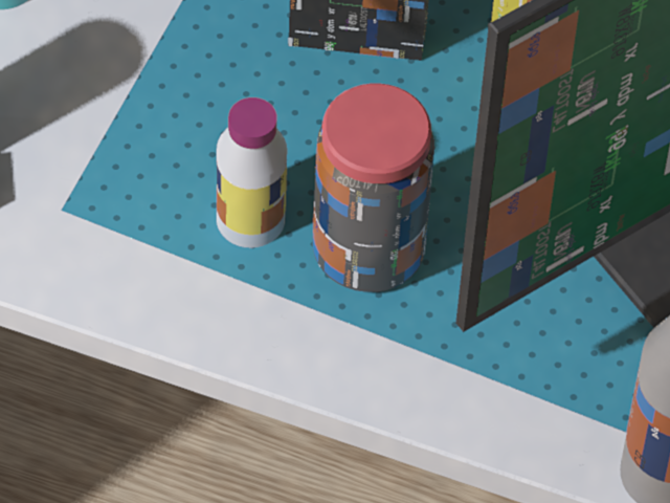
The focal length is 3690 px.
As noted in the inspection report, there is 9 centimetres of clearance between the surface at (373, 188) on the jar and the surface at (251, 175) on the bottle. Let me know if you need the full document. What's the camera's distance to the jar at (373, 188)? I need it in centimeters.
223 centimetres.

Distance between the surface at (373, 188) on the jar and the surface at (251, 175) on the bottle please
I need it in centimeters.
9 centimetres.

